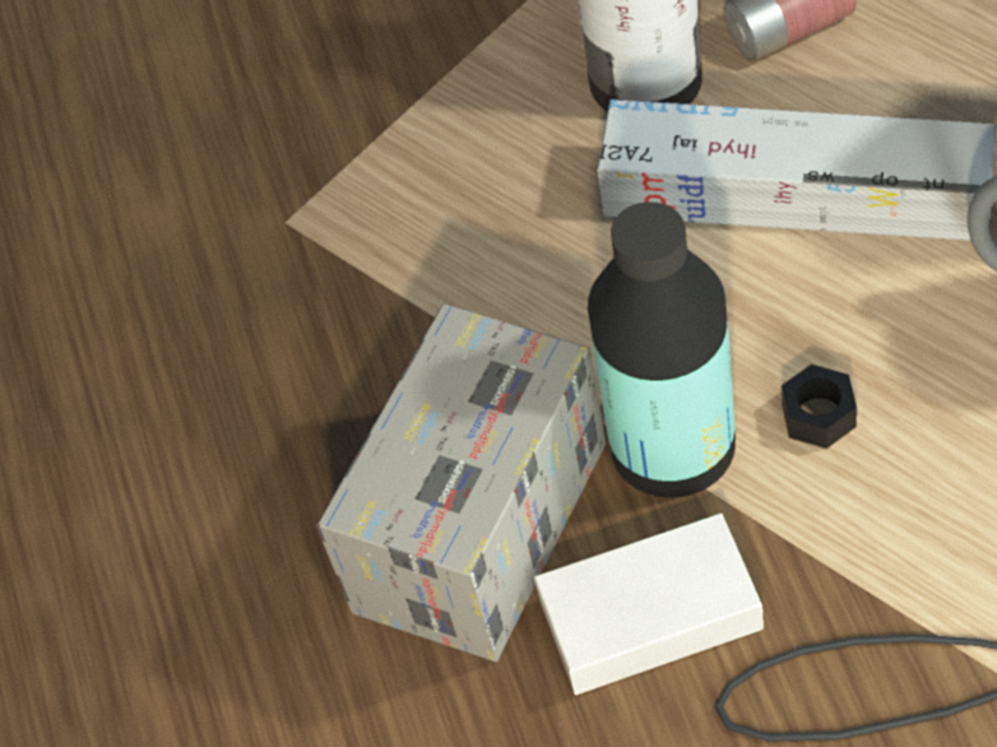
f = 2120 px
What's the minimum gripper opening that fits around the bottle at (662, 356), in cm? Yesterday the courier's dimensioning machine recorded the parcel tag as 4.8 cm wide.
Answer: 5.5
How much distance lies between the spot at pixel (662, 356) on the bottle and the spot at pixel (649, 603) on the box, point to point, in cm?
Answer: 11.1
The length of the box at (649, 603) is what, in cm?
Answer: 8.7
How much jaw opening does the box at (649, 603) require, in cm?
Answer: 5.4
